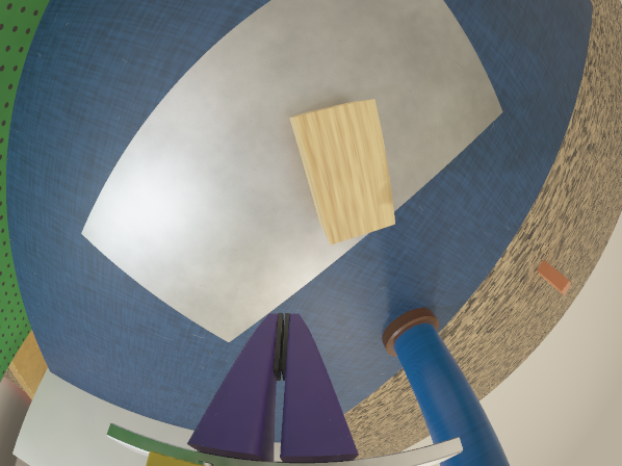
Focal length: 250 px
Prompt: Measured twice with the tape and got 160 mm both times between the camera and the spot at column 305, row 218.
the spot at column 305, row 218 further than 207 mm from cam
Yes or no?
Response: No

